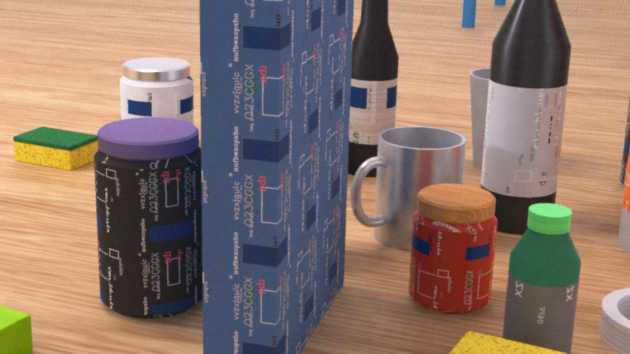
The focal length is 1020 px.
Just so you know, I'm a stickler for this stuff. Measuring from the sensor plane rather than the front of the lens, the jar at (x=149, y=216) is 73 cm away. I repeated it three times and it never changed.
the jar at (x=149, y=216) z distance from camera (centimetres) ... 73
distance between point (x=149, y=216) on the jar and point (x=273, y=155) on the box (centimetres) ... 15.6
